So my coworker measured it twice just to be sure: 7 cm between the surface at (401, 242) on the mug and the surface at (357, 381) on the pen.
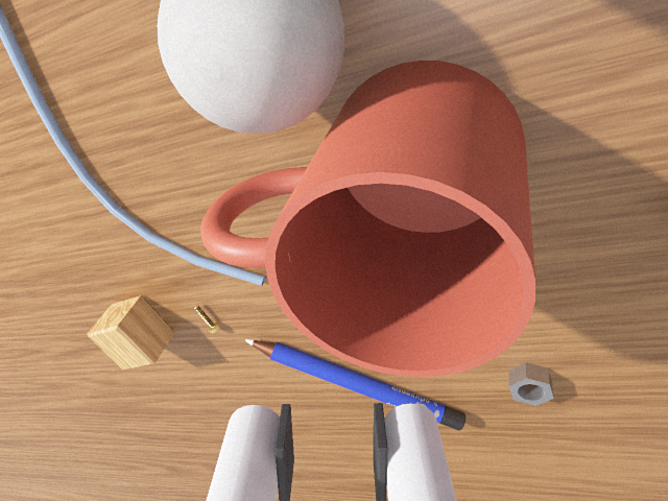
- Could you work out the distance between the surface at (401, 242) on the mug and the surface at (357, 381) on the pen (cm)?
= 7
